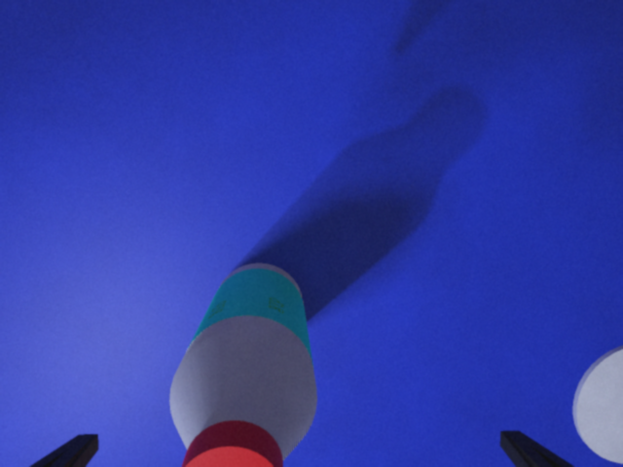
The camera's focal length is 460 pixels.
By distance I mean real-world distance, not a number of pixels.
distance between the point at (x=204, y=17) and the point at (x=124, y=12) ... 4.6 cm
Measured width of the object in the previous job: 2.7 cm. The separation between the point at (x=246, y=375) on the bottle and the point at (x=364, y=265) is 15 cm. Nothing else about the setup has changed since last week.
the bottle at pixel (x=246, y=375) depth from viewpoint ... 15.3 cm
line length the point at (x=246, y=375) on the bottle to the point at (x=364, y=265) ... 15 cm
